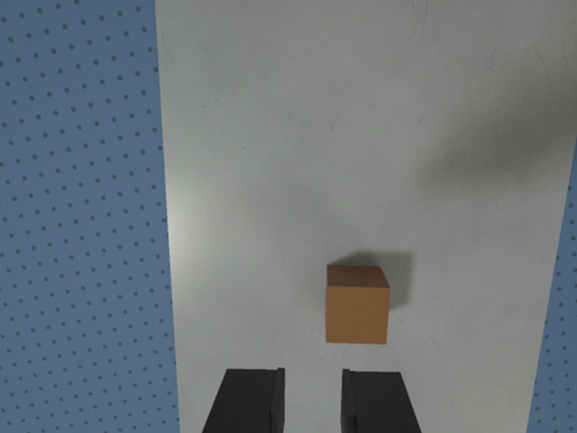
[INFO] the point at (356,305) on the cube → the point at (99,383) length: 17 centimeters.
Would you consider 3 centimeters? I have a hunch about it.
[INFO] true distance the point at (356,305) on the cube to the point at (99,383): 17 centimeters.
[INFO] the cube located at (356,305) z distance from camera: 19 centimeters.
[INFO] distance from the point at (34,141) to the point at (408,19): 21 centimeters.
